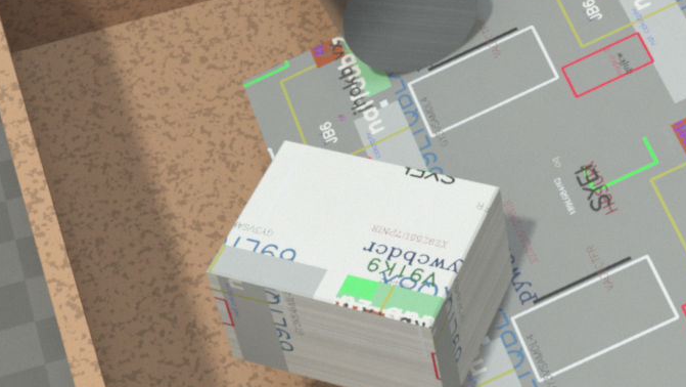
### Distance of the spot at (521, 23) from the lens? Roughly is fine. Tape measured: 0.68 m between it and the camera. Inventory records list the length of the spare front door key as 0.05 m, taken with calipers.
0.68 m

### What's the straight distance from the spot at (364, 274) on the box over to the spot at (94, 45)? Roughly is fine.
Approximately 0.25 m

